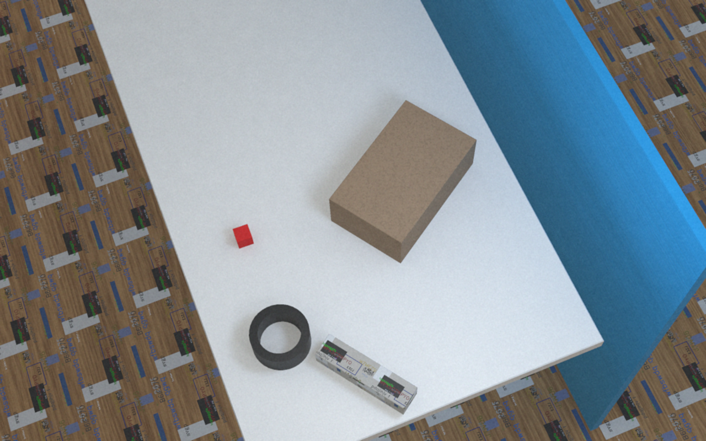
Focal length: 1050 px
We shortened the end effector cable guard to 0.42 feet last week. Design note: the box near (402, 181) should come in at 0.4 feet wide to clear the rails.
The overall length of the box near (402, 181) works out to 0.9 feet.
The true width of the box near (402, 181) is 0.6 feet.
